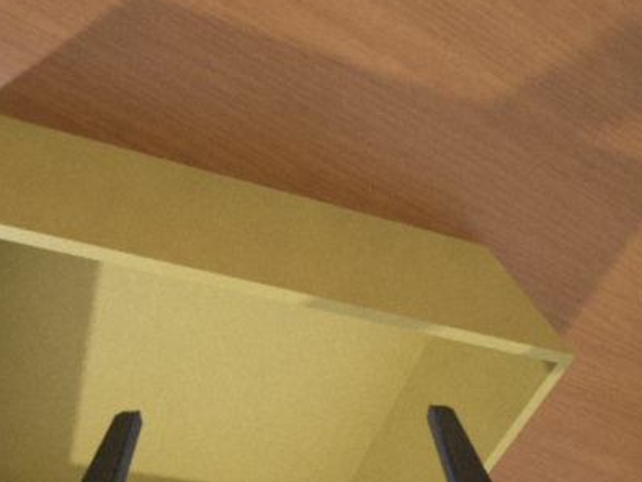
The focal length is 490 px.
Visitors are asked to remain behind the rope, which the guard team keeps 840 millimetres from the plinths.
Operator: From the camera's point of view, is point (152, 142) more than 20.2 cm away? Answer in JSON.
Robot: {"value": false}
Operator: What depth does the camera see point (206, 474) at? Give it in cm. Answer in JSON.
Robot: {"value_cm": 23.6}
